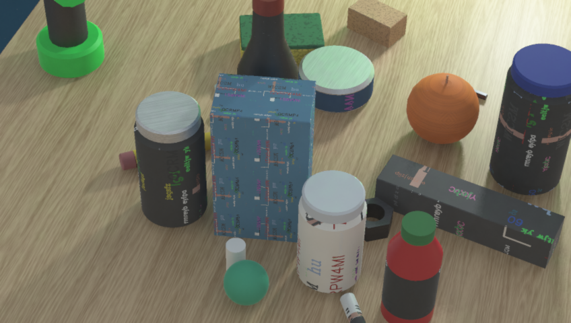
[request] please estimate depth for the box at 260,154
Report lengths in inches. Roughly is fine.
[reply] Estimated at 43 inches.
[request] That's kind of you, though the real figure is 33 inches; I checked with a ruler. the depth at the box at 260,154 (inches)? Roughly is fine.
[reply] That's 33 inches.
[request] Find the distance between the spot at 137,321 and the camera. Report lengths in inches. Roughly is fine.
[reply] The depth is 33 inches.
